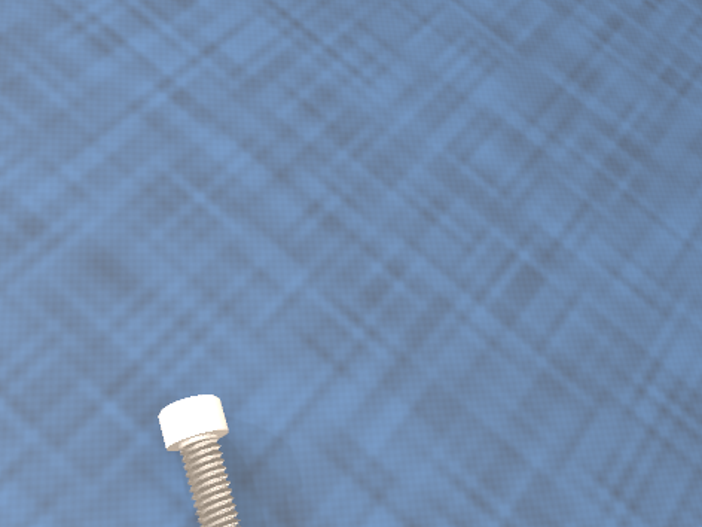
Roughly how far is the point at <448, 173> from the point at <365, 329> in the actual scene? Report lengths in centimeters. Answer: 5 centimetres
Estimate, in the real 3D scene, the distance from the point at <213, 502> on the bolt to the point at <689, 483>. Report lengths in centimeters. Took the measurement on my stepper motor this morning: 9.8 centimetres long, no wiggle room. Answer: 11 centimetres
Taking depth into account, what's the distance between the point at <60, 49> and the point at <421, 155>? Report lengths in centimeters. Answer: 9.3 centimetres
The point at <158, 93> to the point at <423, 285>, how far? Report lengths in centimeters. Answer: 8 centimetres
